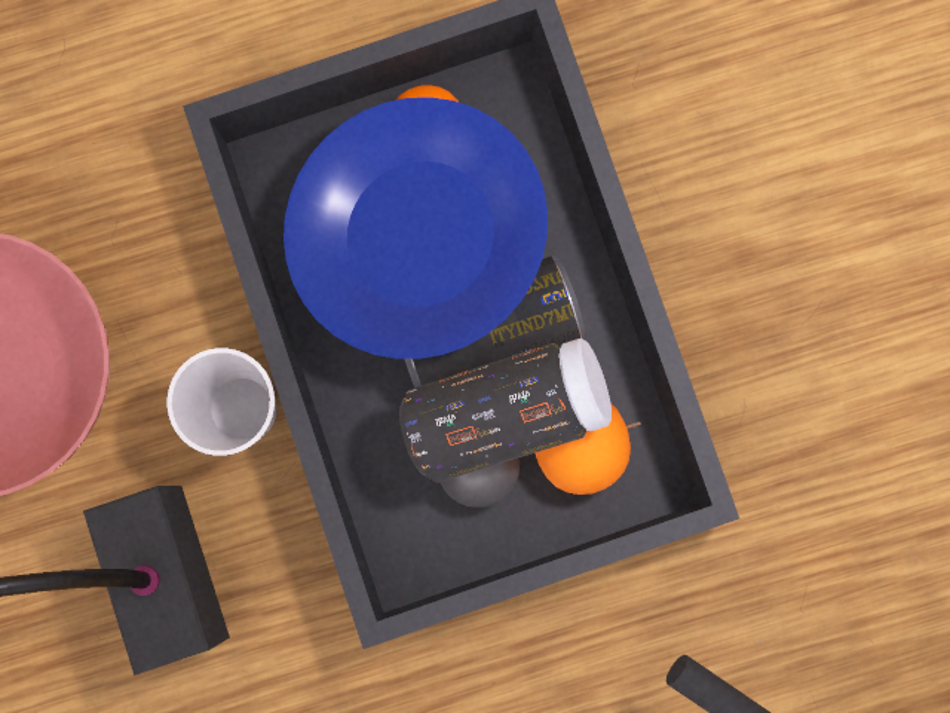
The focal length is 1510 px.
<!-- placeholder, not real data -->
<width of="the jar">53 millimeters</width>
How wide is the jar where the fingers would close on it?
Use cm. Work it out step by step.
Distance from the camera ≈ 95.7 cm
Opposite edges: (489, 365), (519, 456)
Apparent span = √((519 - 489)² + (456 - 365)²) = 96 px
Actual span = distance from the camera × apparent span / focal length = 95.7 × 96 / 1510 = 6.1 cm
